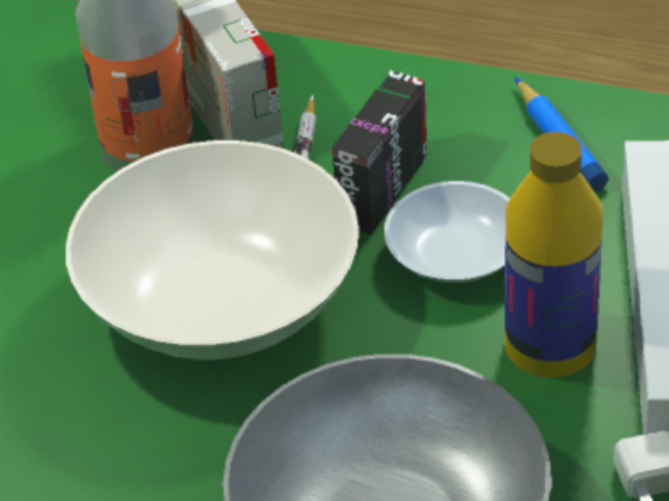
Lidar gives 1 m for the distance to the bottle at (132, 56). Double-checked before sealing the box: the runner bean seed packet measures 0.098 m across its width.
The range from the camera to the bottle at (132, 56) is 1 m.
